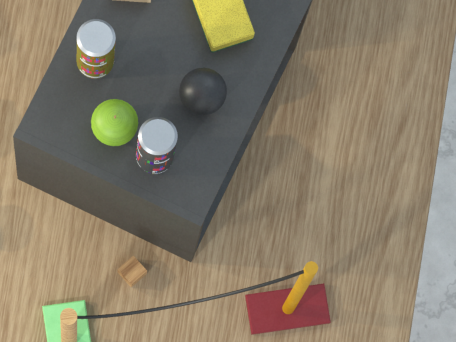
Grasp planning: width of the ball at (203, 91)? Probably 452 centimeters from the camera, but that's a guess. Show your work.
Distance from the camera: about 348.3 cm
Edge pixels: (179, 91), (226, 91)
Size in the image = 226 - 179 = 47 px
Focal length: about 2510 px
Real size = distance from the camera * size in the image / focal length = 348.3 * 47 / 2510 = 6.5 cm
